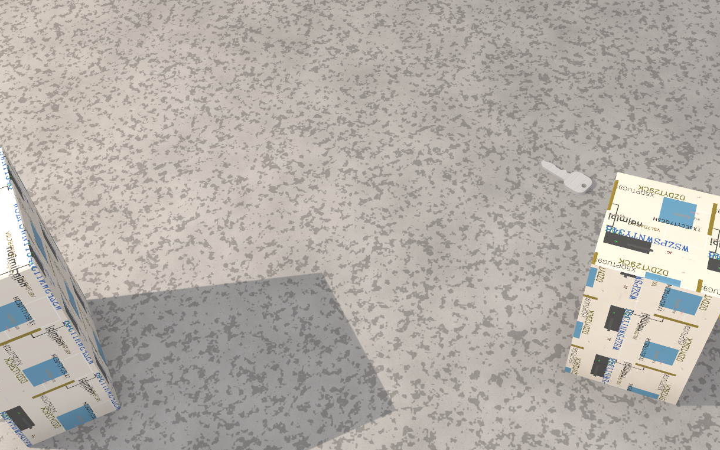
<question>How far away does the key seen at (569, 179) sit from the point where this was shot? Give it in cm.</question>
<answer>67.7 cm</answer>
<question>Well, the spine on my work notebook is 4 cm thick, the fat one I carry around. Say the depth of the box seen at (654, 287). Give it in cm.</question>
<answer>47.9 cm</answer>
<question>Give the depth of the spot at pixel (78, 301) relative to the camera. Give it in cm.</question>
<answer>58.1 cm</answer>
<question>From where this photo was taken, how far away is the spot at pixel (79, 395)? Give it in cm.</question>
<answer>55.1 cm</answer>
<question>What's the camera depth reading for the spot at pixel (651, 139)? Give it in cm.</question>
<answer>70.2 cm</answer>
